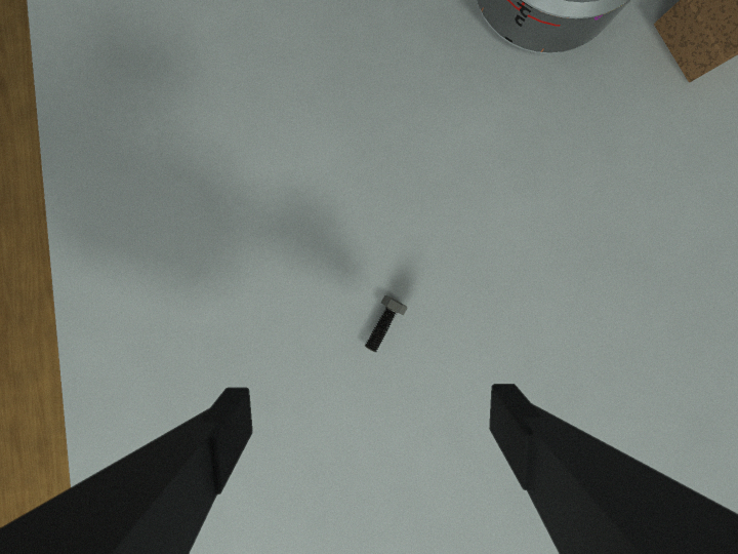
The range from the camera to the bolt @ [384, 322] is 18.9 cm.
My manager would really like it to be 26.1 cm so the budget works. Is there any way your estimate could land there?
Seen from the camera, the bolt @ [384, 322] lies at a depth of 18.9 cm.
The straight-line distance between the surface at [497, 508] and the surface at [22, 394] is 117.1 cm.
